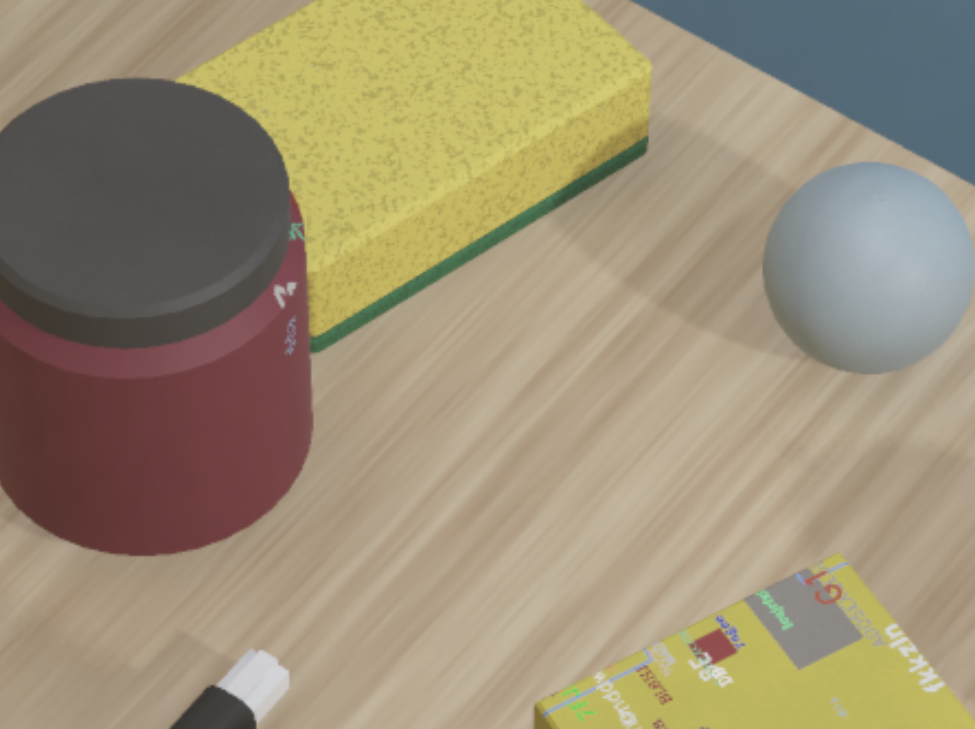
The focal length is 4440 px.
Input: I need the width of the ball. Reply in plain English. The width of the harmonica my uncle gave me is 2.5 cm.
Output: Edge to edge, the ball spans 5.2 cm.
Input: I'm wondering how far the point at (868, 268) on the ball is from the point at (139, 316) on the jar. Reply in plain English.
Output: A straight line from the point at (139, 316) on the jar to the point at (868, 268) on the ball would be 18.9 cm long.
